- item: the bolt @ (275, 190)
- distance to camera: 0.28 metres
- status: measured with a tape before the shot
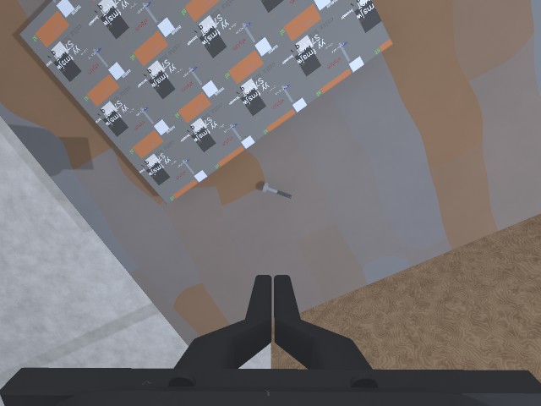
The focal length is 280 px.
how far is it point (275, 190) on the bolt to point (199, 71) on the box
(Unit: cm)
12.3 centimetres
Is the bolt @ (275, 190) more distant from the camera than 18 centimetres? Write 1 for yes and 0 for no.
1
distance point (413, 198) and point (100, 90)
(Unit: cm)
30.3 centimetres
